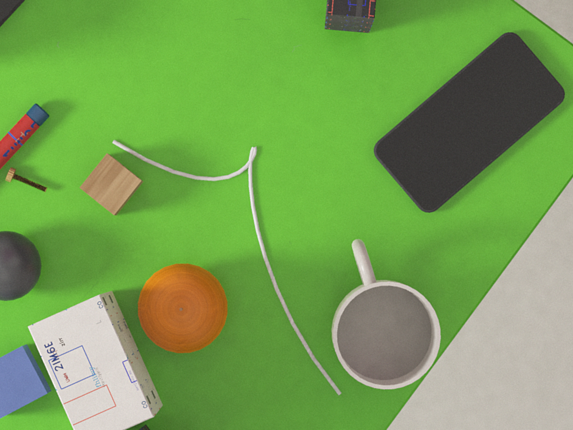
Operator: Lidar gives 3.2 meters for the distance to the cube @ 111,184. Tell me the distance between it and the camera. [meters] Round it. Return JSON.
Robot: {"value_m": 3.2}
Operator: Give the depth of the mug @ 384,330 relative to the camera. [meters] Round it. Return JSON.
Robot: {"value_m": 3.2}
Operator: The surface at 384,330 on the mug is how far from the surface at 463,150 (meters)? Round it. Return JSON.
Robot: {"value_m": 0.2}
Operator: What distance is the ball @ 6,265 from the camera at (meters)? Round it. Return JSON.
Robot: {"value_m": 3.2}
